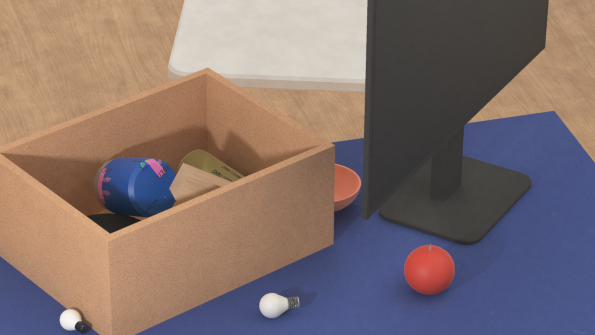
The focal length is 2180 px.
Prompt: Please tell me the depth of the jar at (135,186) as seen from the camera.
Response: 3.11 m

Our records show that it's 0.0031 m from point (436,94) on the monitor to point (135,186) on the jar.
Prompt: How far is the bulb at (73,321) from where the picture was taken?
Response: 3.01 m

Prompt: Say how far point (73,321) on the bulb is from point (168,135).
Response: 0.42 m

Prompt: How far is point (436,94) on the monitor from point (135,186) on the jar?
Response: About 0.45 m, going by the photo. Is 0.0031 m a typo?

